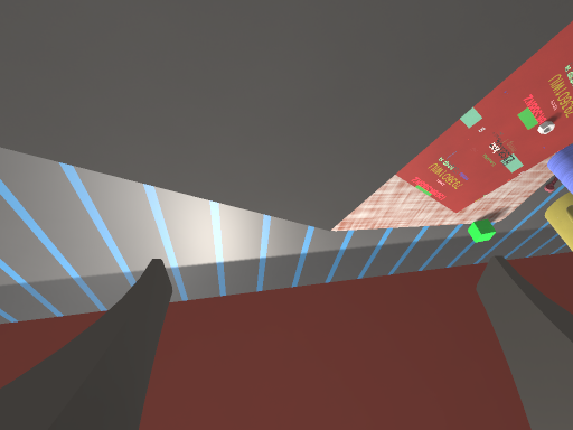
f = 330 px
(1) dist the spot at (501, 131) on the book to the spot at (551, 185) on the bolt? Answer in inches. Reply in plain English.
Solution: Taking depth into account, the spot at (501, 131) on the book and the spot at (551, 185) on the bolt are 7.3 in apart.
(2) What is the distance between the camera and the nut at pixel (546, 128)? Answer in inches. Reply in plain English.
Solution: The range from the camera to the nut at pixel (546, 128) is 11.3 in.
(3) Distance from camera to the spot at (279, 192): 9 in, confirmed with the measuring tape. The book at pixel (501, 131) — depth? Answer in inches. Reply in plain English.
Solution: Measured from the camera, the book at pixel (501, 131) is 12 in away.
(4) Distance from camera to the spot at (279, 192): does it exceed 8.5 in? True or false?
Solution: true
